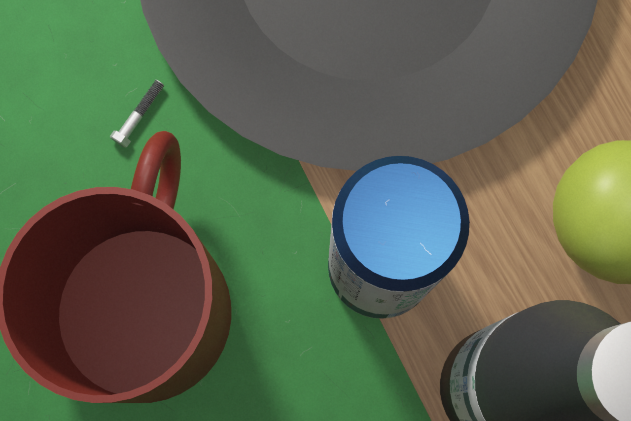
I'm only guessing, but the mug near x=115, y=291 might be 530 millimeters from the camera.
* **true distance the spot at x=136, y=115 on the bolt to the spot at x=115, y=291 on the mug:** 91 millimeters.
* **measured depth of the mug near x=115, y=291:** 519 millimeters.
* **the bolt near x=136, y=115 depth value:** 533 millimeters.
